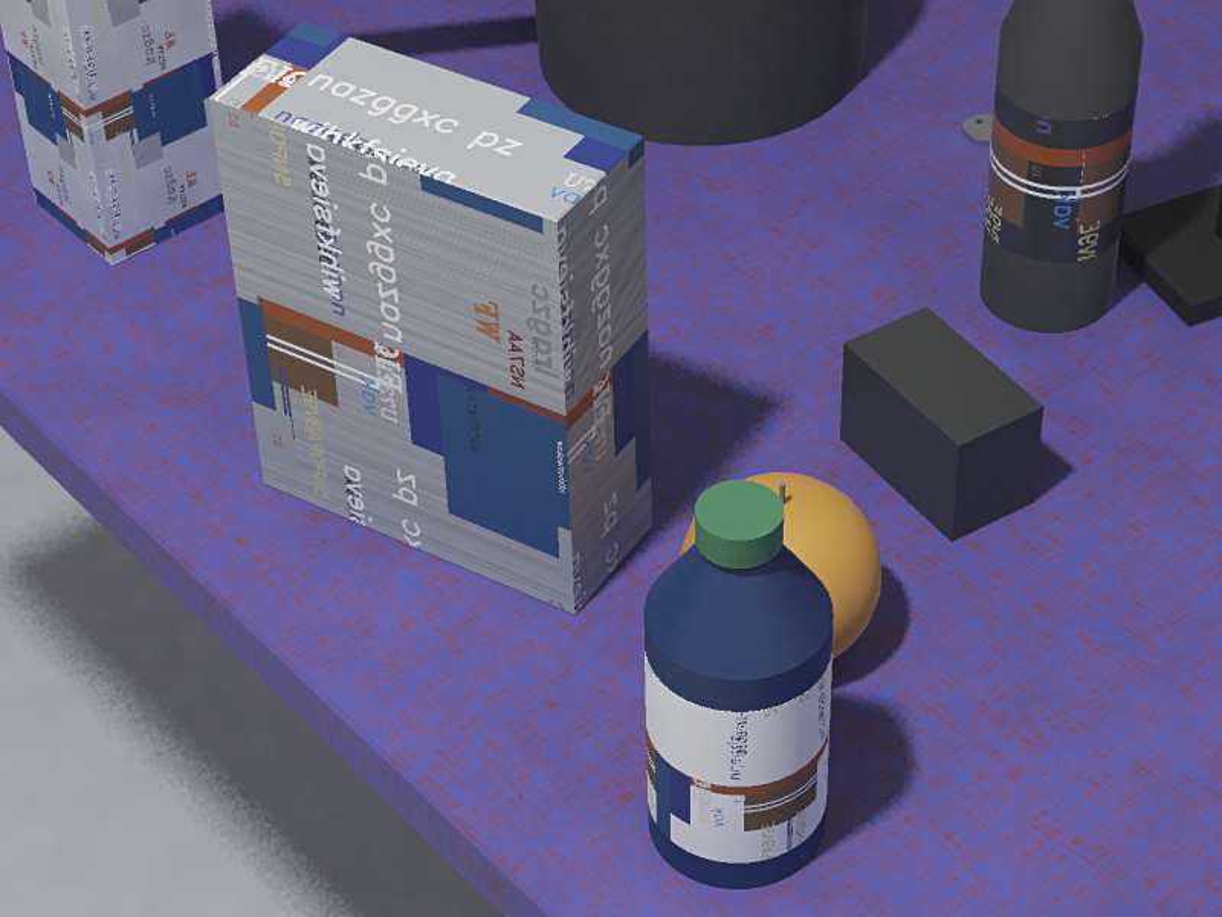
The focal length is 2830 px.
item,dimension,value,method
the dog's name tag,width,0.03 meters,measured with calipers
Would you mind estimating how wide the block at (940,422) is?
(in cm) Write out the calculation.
Depth ≈ 117.3 cm
Edges: (884, 480), (993, 364)
Span in pixels = sqrt((993 - 884)^2 + (480 - 364)^2) = 159 px
True span = depth * span in pixels / focal length = 117.3 * 159 / 2830 = 6.6 cm
